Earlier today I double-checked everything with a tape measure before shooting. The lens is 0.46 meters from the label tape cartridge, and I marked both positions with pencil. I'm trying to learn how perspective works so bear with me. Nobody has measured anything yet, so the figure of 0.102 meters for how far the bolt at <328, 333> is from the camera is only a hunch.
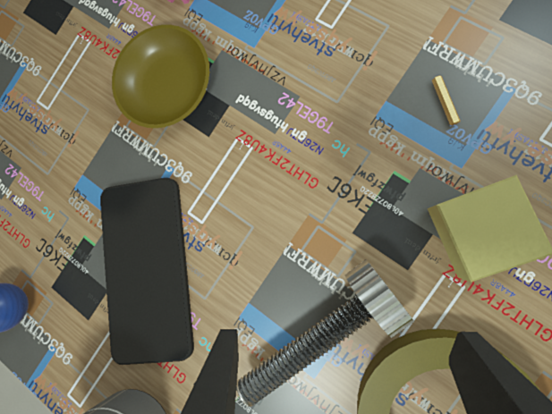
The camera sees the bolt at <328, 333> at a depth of 0.238 meters.
